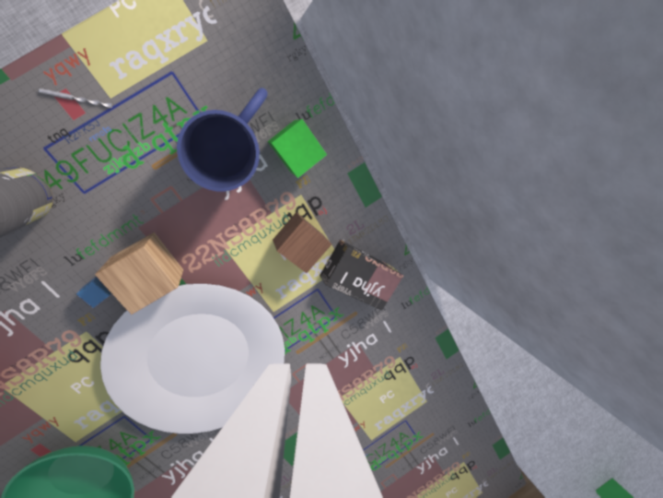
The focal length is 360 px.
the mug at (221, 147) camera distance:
15 inches
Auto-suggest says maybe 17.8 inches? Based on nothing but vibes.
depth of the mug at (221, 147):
15 inches
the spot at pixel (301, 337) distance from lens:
19 inches
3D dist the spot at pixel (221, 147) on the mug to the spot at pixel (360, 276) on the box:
8.5 inches
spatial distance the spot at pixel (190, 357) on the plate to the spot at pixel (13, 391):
7.4 inches
